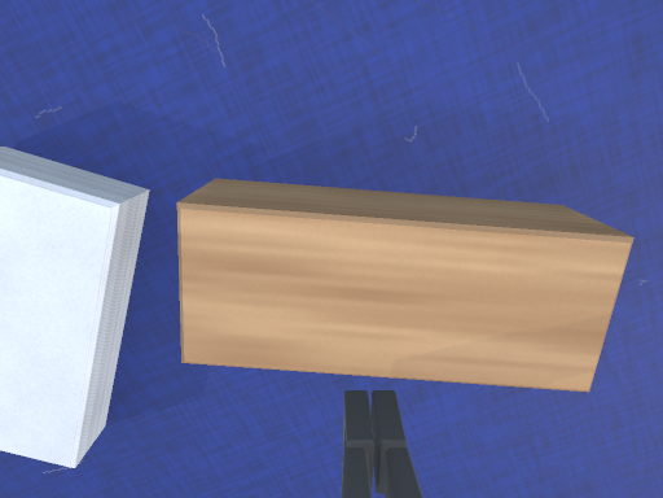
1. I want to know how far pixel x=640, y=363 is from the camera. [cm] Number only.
14.9
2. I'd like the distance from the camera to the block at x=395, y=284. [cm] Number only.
10.3
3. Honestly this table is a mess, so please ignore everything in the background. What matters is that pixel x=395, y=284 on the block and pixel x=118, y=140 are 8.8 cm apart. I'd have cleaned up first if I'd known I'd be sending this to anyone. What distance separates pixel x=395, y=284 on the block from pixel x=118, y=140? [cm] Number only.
8.8
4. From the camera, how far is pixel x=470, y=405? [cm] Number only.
15.4
